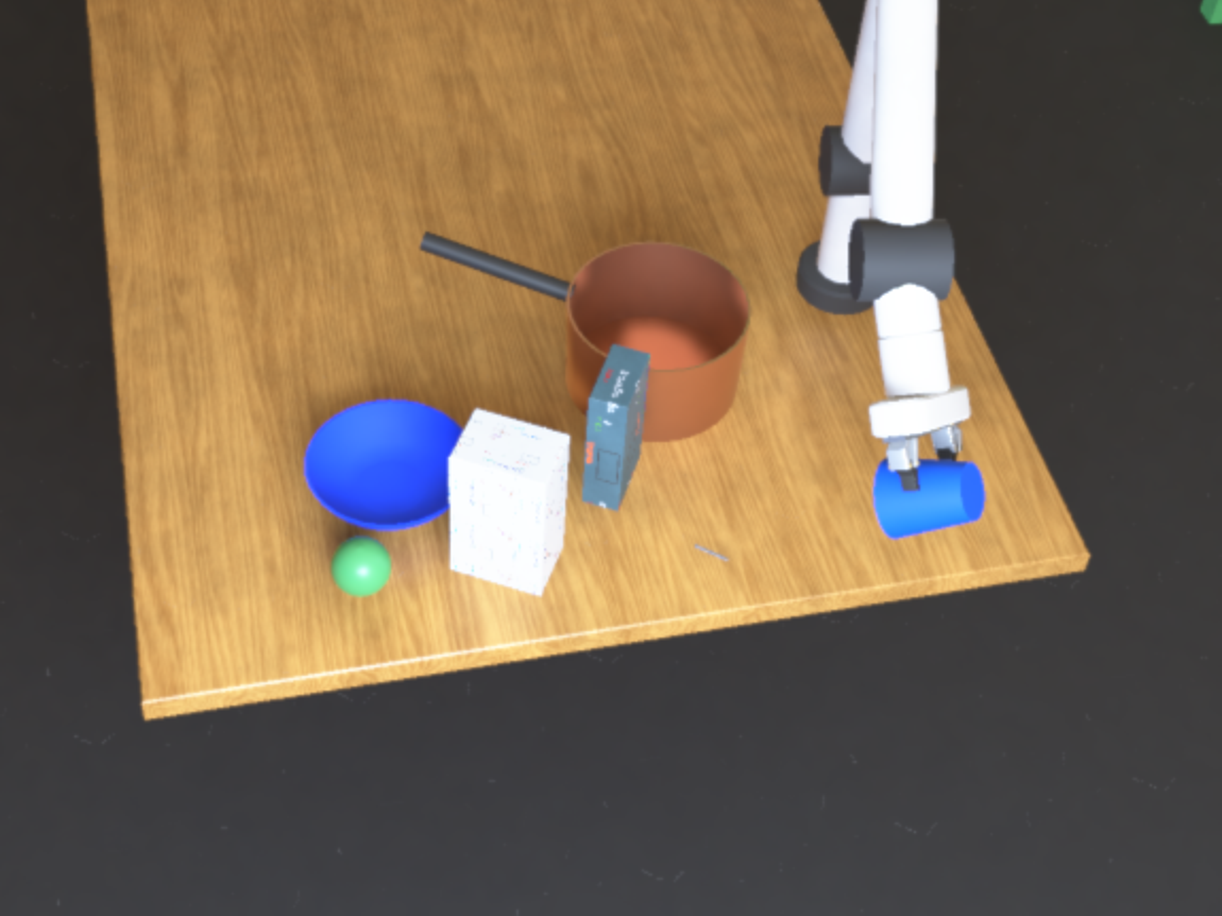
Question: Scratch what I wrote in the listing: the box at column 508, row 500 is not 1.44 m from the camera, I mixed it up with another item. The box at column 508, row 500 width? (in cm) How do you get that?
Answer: Depth ≈ 188.2 cm
Edges: (451, 498), (563, 504)
Size in the image = sqrt((563 - 451)^2 + (504 - 498)^2) = 112 px
Focal length ≈ 1930 px
True size = depth * size in the image / focal length = 188.2 * 112 / 1930 = 10.9 cm
